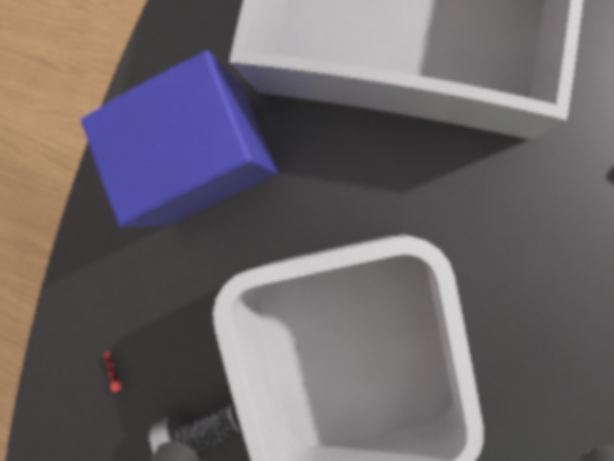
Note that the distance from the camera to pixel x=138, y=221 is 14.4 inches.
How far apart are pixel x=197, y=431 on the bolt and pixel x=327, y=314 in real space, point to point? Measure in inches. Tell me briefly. Straight line: 5 inches.
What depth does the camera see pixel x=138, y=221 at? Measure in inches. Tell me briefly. Depth: 14.4 inches.
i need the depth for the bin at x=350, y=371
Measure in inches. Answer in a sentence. The depth is 16.4 inches.
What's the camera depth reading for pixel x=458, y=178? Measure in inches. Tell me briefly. Depth: 16.2 inches.
